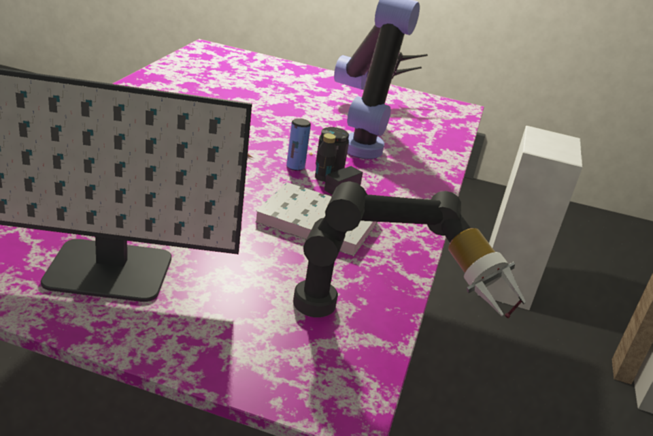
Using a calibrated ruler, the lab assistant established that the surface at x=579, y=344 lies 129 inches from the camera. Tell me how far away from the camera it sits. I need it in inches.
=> According to the information above, 129 inches.
